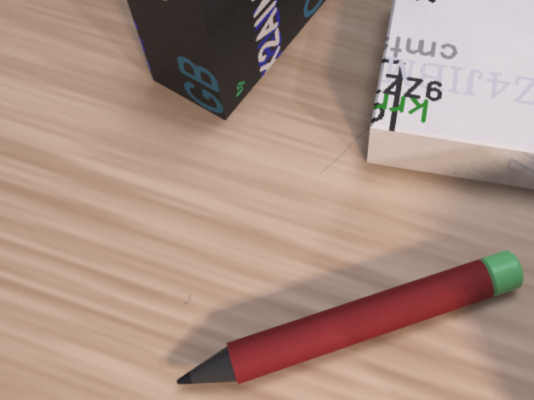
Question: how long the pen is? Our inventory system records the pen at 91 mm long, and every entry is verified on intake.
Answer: 91 mm

